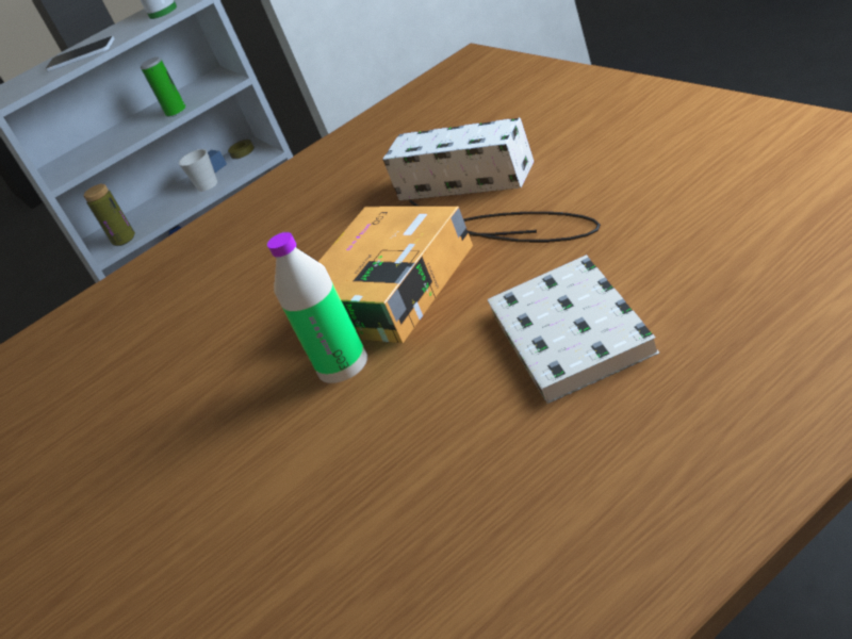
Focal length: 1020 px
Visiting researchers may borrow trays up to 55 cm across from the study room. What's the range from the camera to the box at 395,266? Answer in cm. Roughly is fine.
128 cm
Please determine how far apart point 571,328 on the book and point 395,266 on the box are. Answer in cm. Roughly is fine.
26 cm
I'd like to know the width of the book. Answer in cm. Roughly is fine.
13 cm
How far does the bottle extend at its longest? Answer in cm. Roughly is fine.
20 cm
